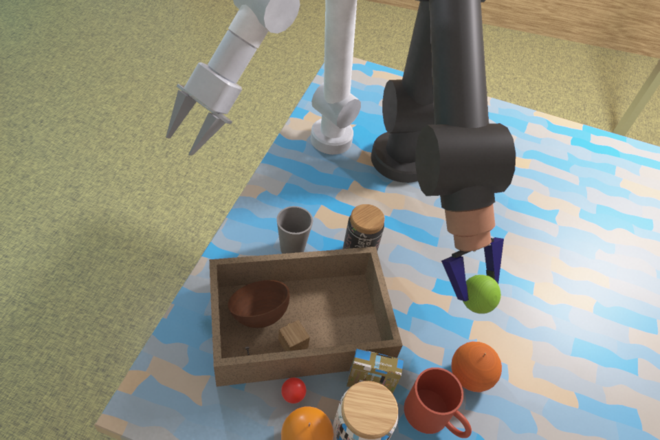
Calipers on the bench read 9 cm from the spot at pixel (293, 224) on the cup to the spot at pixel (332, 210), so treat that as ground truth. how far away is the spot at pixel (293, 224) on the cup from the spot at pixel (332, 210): 9 cm
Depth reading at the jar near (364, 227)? approximately 72.9 cm
